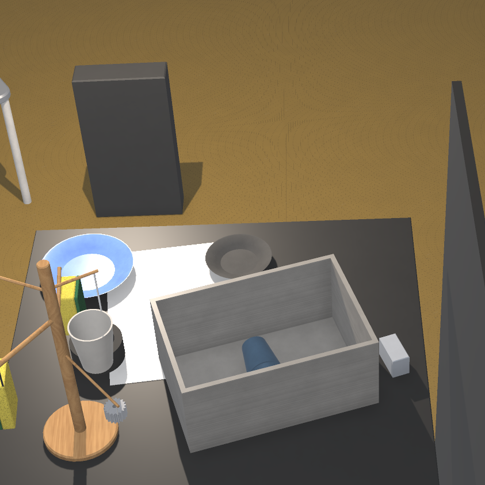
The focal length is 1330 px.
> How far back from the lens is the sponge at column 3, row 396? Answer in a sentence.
In camera coordinates, the sponge at column 3, row 396 has a depth of 2.31 meters.
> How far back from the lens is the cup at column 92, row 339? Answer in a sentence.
Relative to the camera, the cup at column 92, row 339 sits at a depth of 2.34 meters.
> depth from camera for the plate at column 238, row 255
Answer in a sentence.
Relative to the camera, the plate at column 238, row 255 sits at a depth of 2.92 meters.
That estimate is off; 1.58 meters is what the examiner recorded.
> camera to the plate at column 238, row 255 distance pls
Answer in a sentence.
Relative to the camera, the plate at column 238, row 255 sits at a depth of 1.58 meters.
